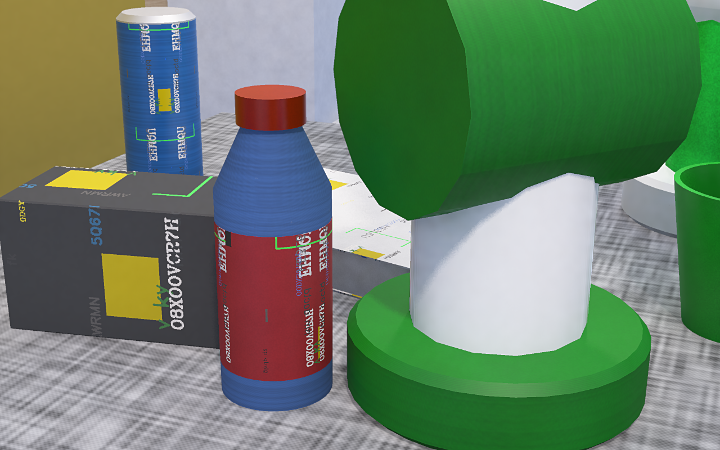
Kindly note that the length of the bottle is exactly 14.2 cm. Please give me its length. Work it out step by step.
Physical span: about 14.2 cm (your figure)
So the length is 14.2 cm.
